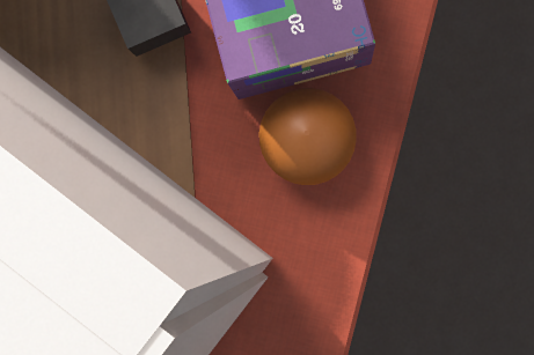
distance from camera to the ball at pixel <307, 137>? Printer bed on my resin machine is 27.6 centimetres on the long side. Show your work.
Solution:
Actual size ≈ 4.1 cm
Endpoints: (260, 136), (356, 136)
Size in the image = 356 - 260 = 96 px
Focal length ≈ 1390 px
Depth = focal length * actual size / size in the image = 1390 * 4.1 / 96 = 59.4 cm
